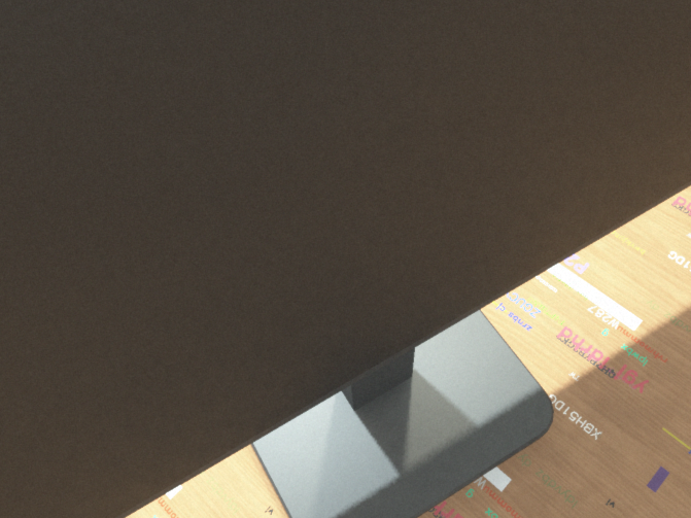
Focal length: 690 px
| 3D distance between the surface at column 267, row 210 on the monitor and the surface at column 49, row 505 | 21.4 cm |
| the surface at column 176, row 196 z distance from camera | 22.6 cm |
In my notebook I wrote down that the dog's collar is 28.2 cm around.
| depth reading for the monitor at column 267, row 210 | 26 cm |
